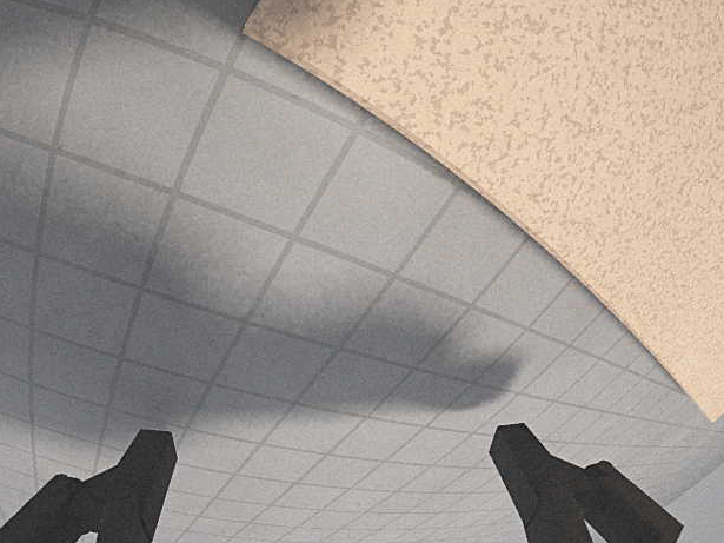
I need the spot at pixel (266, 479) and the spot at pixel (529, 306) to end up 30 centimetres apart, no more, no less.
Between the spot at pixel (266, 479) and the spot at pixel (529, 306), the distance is 10 centimetres.
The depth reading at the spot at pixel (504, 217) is 8 centimetres.
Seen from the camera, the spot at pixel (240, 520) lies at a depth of 15 centimetres.
